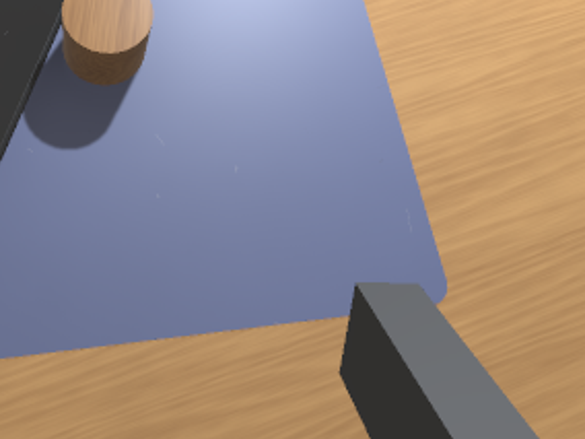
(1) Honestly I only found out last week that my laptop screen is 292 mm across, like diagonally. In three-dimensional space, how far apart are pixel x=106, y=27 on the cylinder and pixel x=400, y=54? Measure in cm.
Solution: Approx. 16.3 centimeters.
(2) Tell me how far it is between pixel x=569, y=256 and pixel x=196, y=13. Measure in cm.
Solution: Approx. 21.6 centimeters.
